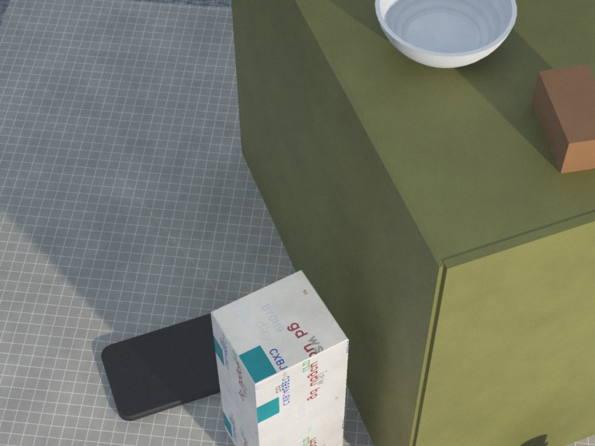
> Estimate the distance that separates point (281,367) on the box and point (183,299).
I'd say 27.5 centimetres.
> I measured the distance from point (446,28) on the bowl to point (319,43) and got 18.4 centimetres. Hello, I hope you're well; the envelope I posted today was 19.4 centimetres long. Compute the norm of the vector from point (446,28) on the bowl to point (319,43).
I get 18.4 centimetres.
